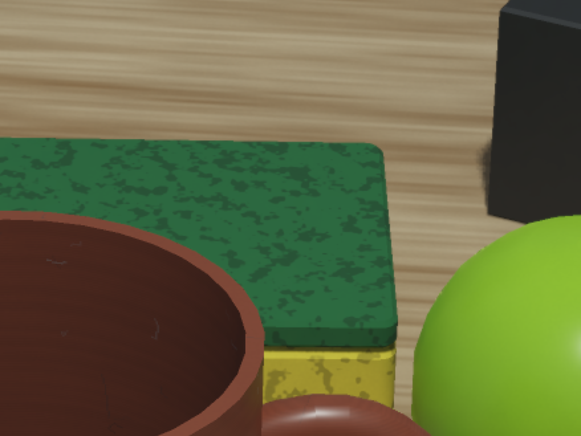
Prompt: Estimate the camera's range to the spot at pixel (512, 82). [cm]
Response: 97

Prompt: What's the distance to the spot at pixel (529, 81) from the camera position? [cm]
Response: 96.8

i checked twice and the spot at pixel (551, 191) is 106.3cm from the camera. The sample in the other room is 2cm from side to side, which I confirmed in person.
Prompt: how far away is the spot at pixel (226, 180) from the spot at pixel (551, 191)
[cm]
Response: 9.1

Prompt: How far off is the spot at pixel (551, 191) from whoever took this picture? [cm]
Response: 106.3

